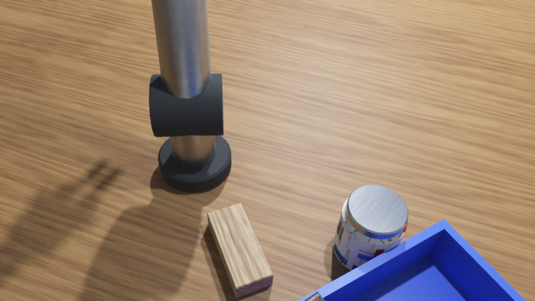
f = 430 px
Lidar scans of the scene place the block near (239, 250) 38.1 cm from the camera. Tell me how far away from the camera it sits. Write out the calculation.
Depth = 38.1 cm, as given
No estimate is needed, so the answer is 38.1 cm.
